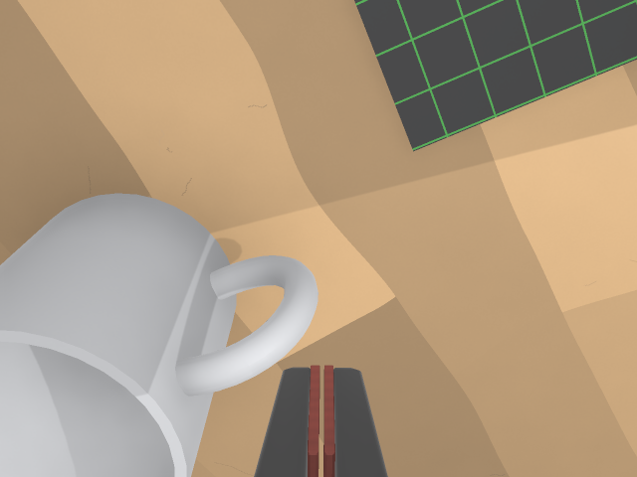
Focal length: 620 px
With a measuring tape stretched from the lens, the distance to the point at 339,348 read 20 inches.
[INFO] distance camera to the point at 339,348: 20 inches
